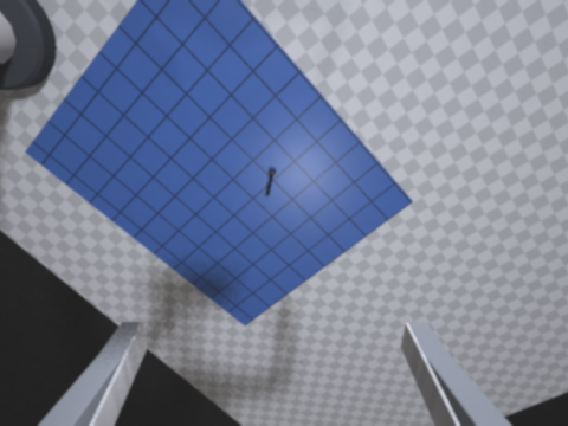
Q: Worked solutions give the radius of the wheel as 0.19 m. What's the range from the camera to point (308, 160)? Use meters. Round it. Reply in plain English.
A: I'd say 0.35 m.
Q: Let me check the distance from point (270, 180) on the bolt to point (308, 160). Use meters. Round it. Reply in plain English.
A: I get 0.04 m.
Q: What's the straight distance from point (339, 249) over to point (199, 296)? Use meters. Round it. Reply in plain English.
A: Around 0.18 m, point to point.
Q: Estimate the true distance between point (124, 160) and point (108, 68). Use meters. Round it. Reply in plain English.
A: It comes to 0.09 m.
